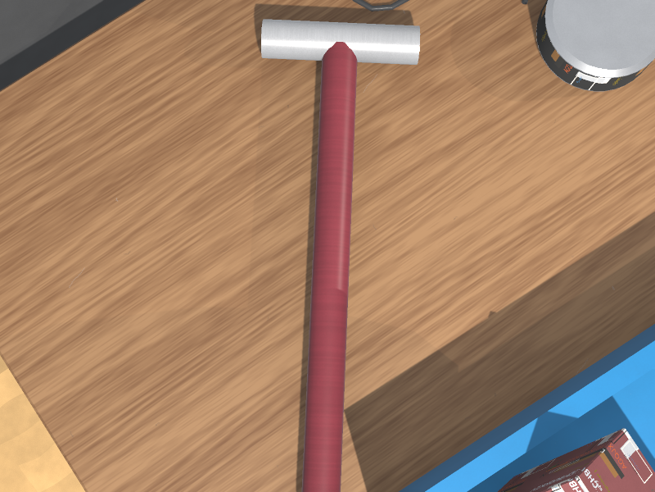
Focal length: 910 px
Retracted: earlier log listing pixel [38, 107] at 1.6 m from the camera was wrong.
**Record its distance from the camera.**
Somewhere near 0.64 m.

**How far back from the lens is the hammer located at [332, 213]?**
I'd estimate 0.61 m.

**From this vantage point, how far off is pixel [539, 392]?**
0.61 m, roughly.

